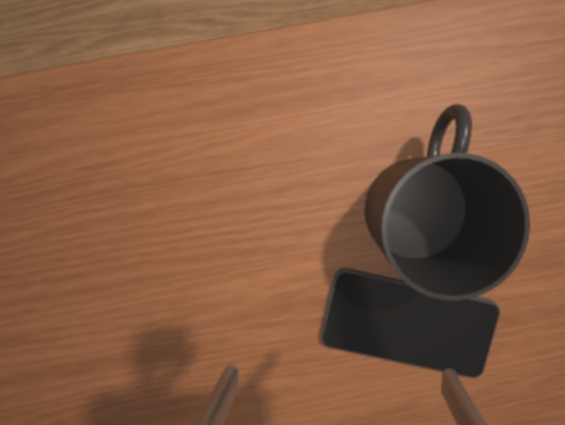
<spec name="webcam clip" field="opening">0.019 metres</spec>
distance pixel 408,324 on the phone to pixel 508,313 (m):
0.095
